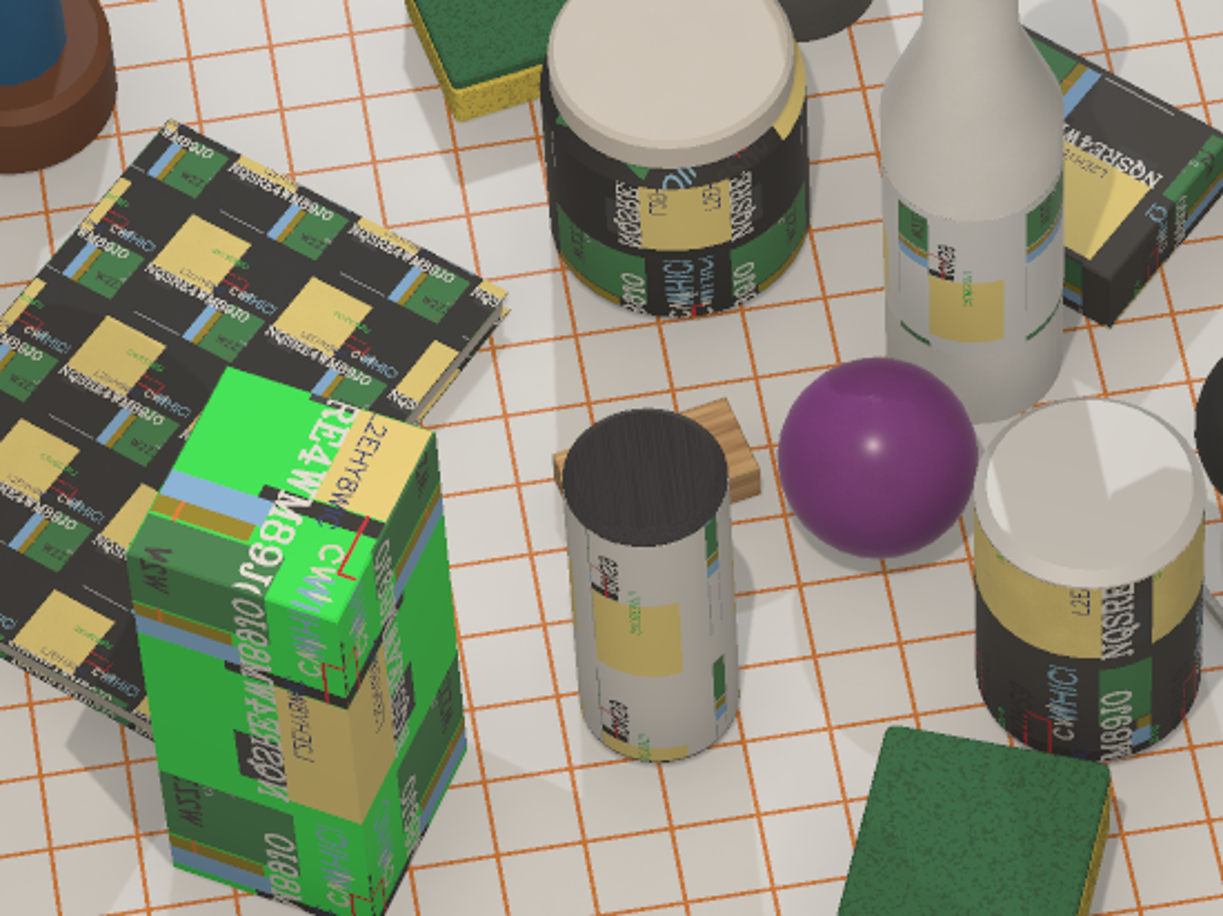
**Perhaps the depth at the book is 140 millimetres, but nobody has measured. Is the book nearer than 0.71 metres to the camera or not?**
no

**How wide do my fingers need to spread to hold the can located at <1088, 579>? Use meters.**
0.07 metres

